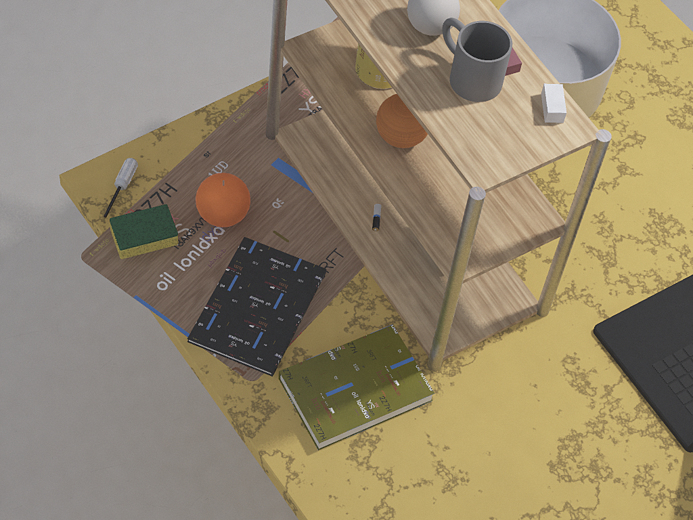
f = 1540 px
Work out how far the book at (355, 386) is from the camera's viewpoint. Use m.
2.12

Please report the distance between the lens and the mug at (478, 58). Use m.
1.94

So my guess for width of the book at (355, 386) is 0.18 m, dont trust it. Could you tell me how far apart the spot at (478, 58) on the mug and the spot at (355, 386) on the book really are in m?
0.49

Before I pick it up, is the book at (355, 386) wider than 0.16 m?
No

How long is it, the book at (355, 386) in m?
0.18

